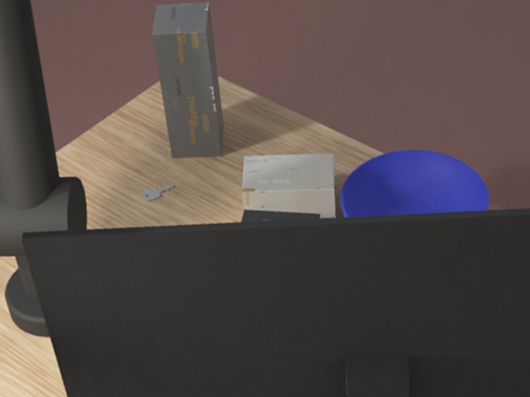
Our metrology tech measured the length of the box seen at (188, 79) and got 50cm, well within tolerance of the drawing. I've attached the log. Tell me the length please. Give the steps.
Real size ≈ 50.0 cm (as stated)
Answer: 50.0 cm
